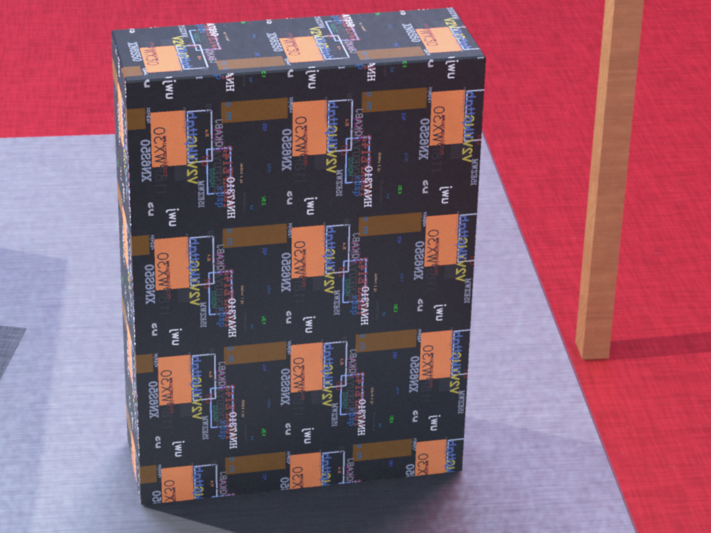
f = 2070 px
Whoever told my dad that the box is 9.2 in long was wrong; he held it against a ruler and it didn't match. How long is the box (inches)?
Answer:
8.8 in
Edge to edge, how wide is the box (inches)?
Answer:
6.3 in
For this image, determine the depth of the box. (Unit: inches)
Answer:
35.9 in
